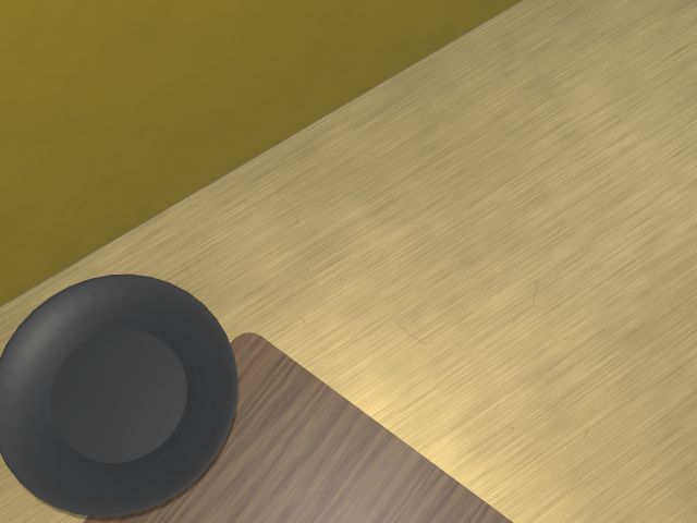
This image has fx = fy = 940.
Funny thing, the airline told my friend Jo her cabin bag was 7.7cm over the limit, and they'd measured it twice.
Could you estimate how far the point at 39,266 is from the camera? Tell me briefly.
The depth of the point at 39,266 is 105.8cm.

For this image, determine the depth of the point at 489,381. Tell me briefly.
The range from the camera to the point at 489,381 is 62.6cm.

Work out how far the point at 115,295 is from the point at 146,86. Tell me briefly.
The Euclidean distance from the point at 115,295 to the point at 146,86 measures 32.9cm.

